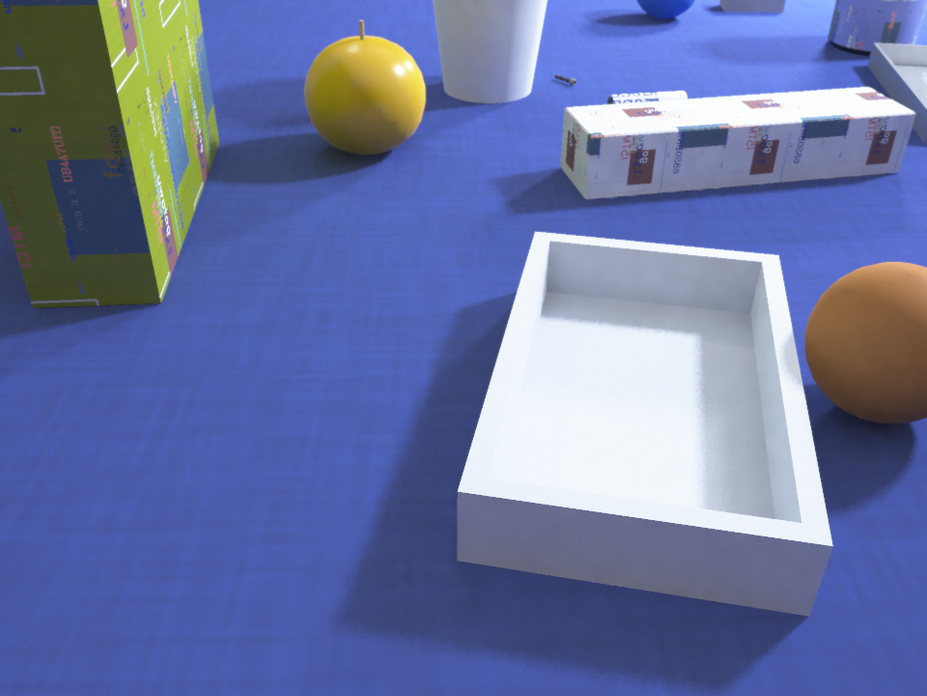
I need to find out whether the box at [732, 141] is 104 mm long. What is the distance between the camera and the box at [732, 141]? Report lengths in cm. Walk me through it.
Actual span ≈ 19.4 cm
Edge pixels: (561, 154), (911, 130)
Apparent span = sqrt((911 - 561)^2 + (154 - 130)^2) = 351 px
Focal length ≈ 900 px
Distance from the camera = focal length * actual span / apparent span = 900 * 19.4 / 351 = 49.7 cm
